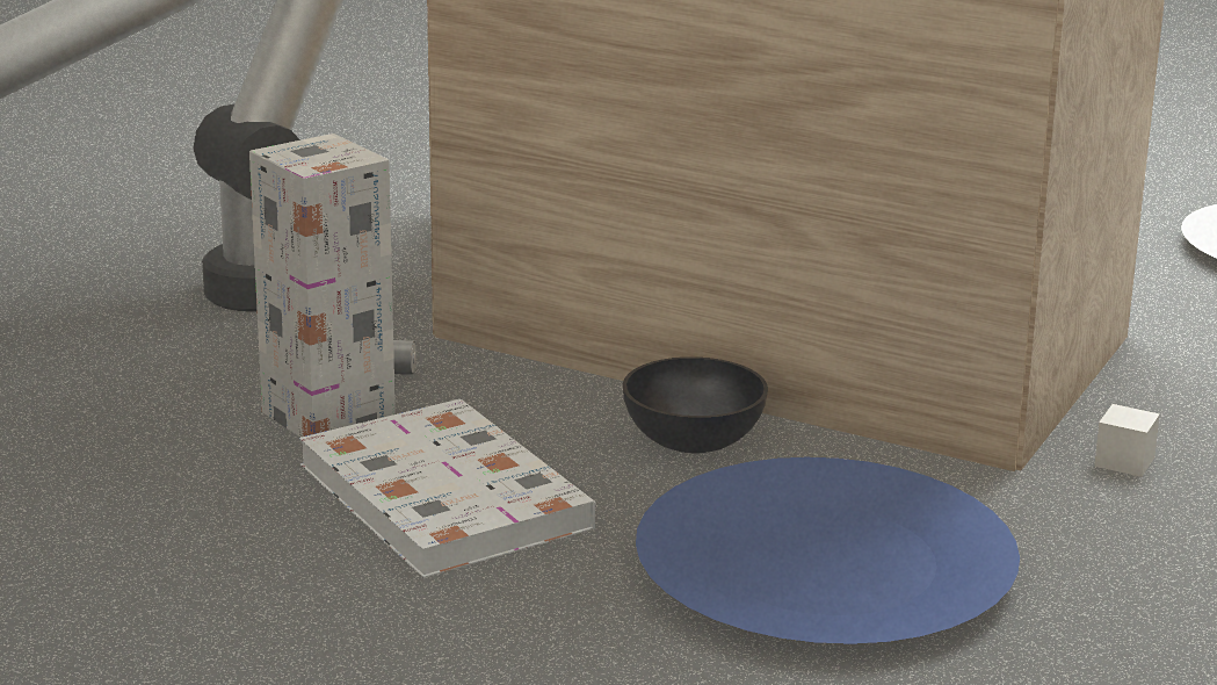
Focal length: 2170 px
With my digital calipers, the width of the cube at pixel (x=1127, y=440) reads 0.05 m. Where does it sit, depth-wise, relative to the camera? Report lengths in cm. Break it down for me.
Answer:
Real size = 5.0 cm (as stated)
Edges: (1097, 434), (1154, 446)
Size in the image = √((1154 − 1097)² + (446 − 434)²) = 58 px
Depth = focal length × real size ÷ size in the image = 2170 × 5.0 ÷ 58 = 187.1 cm
